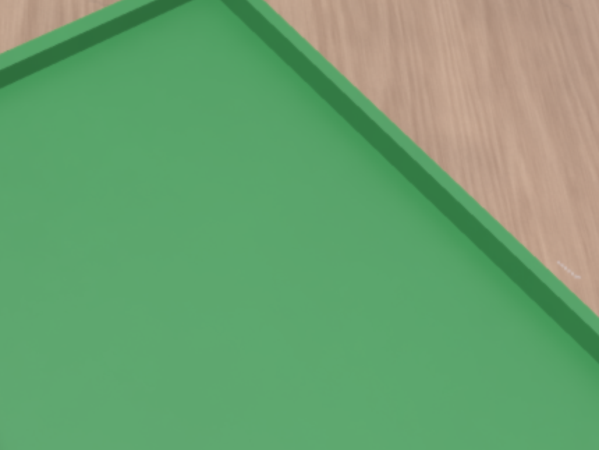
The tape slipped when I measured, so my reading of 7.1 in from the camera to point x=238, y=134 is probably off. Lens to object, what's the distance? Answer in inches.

13 in

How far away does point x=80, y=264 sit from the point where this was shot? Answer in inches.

11.6 in

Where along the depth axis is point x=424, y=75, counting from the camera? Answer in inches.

14.4 in

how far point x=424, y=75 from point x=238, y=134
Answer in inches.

2.5 in

